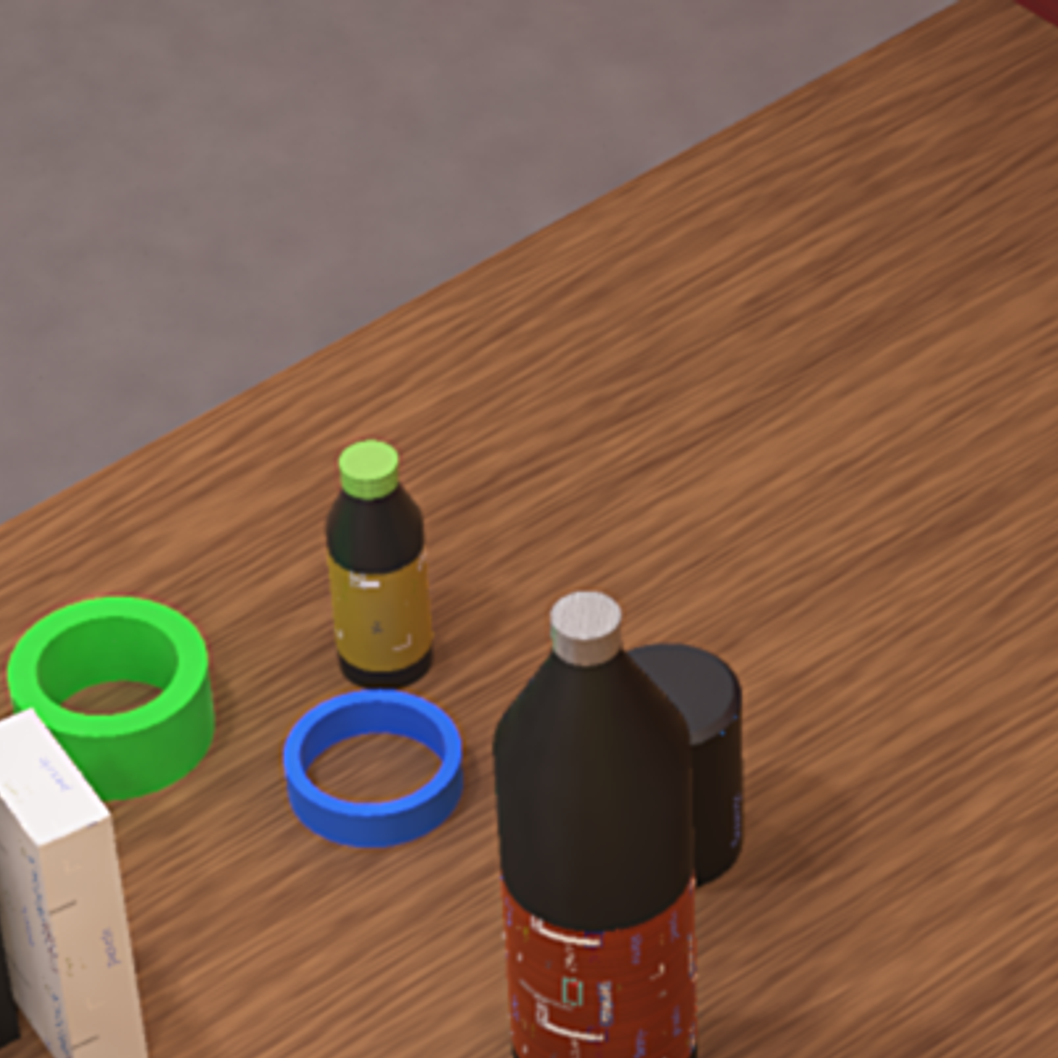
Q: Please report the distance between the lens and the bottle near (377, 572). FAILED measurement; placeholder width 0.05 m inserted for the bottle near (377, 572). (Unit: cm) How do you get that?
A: Real size ≈ 5.0 cm
Endpoints: (329, 571), (425, 562)
Size in the image = sqrt((425 - 329)^2 + (571 - 562)^2) = 96 px
Focal length ≈ 4370 px
Distance = focal length * real size / size in the image = 4370 * 5.0 / 96 = 227.6 cm
